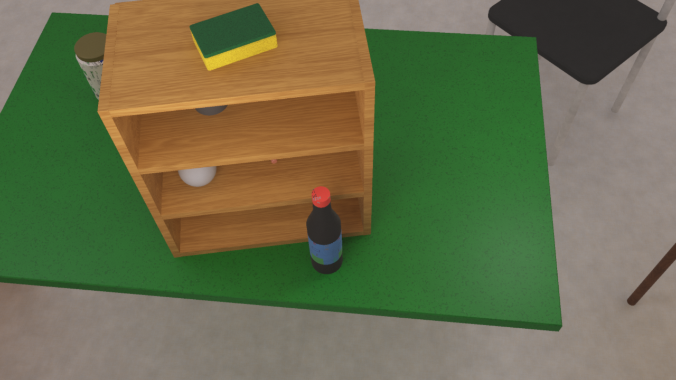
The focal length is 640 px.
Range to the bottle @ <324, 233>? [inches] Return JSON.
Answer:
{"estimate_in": 42.6}
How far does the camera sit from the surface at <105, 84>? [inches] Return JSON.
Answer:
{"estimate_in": 35.4}
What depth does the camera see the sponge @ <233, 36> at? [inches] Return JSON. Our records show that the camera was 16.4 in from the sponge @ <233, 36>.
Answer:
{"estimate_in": 16.4}
